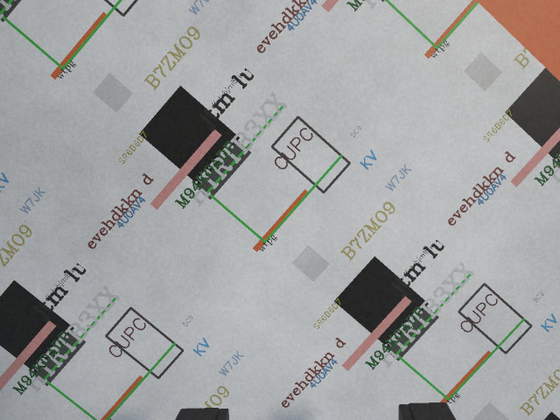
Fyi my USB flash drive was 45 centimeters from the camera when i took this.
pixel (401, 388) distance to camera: 19 centimeters
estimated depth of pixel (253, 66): 18 centimeters
